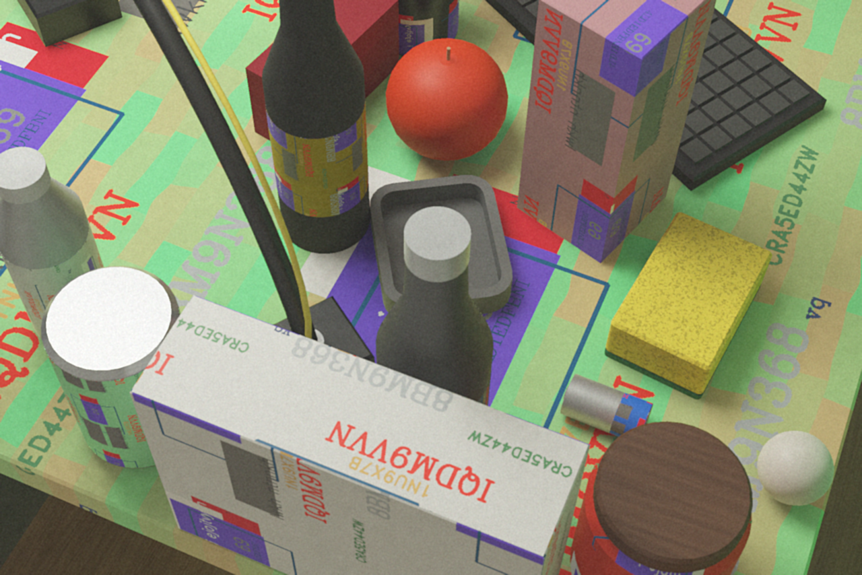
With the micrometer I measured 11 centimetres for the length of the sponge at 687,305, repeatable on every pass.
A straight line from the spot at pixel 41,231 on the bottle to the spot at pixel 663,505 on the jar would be 38 centimetres long.
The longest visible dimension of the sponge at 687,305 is 11 centimetres.
